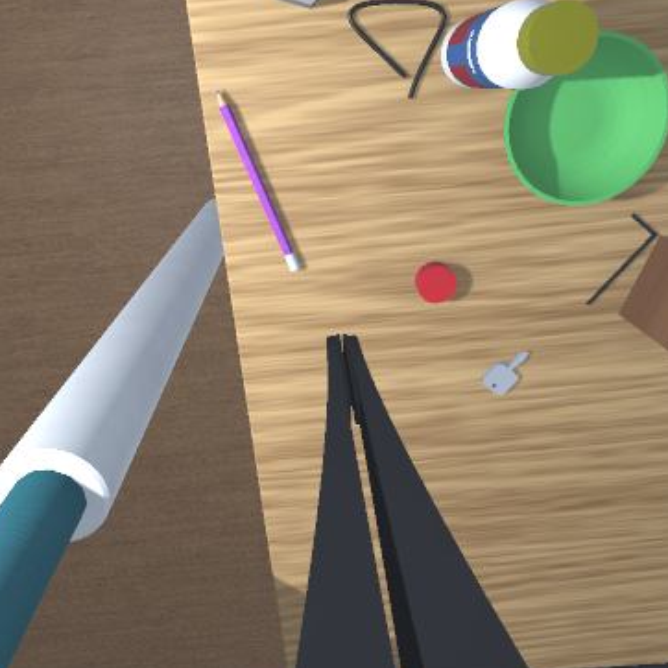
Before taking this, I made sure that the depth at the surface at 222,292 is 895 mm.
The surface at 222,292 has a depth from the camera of 895 mm.
